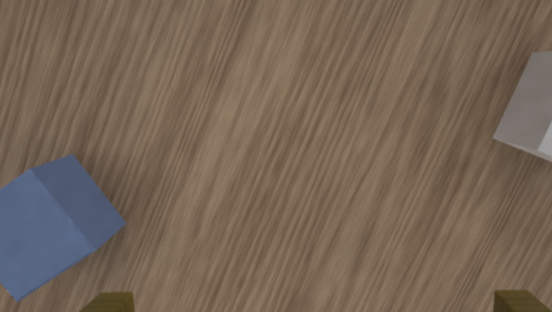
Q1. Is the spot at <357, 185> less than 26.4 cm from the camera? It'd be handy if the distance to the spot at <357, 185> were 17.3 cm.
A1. yes

